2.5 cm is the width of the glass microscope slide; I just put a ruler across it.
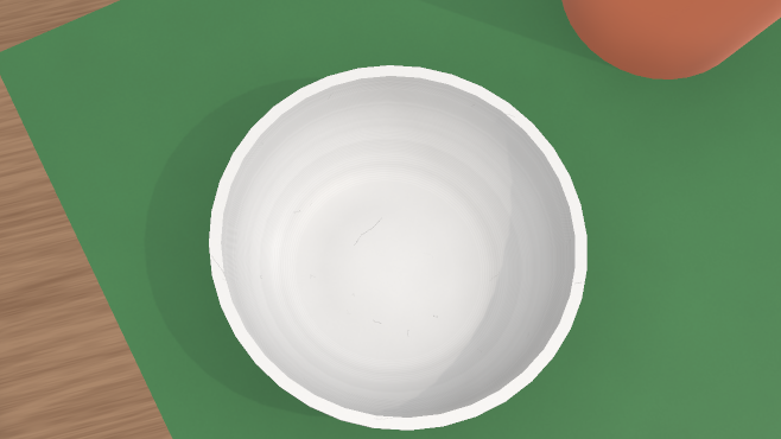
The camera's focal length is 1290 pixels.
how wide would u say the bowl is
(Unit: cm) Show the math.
Distance ≈ 32.2 cm
Edge pixels: (233, 329), (562, 165)
Size in the image = √((562 − 233)² + (329 − 165)²) = 368 px
Physical size = distance × size in the image / focal length = 32.2 × 368 / 1290 = 9.2 cm
